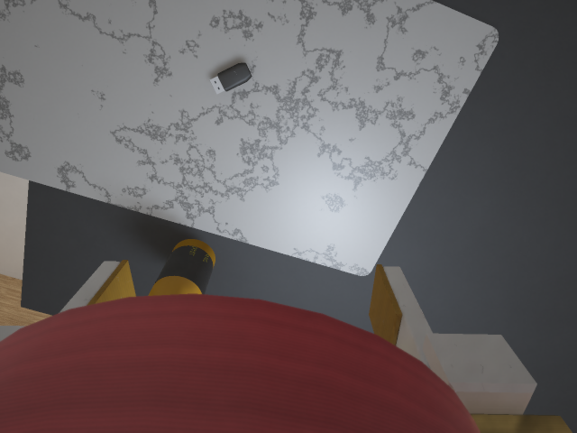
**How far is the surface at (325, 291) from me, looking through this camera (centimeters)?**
44.9 centimeters.

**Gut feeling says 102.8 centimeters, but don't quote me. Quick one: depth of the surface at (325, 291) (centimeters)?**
44.9 centimeters.

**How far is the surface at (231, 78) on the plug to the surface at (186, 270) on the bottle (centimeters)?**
19.6 centimeters.

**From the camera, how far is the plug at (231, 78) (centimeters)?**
32.2 centimeters.

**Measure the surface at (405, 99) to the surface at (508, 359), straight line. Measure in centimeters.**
31.9 centimeters.

